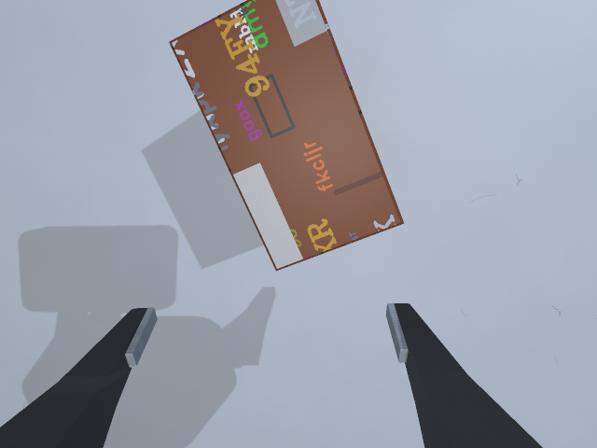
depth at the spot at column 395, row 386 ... 22 cm
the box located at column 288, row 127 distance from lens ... 9.9 cm
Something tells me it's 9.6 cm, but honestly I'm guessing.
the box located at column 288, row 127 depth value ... 9.9 cm
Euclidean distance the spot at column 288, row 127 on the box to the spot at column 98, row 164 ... 14.5 cm
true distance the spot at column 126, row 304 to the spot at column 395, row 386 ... 15.7 cm
